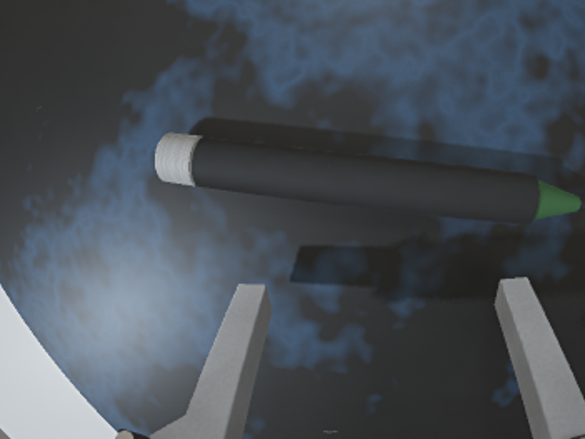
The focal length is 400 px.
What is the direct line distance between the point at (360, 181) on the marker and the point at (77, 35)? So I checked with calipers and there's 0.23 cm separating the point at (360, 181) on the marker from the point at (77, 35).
Roughly 12.8 cm. The 0.23 cm figure must have the wrong number or unit.
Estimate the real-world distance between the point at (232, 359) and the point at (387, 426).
7.3 cm
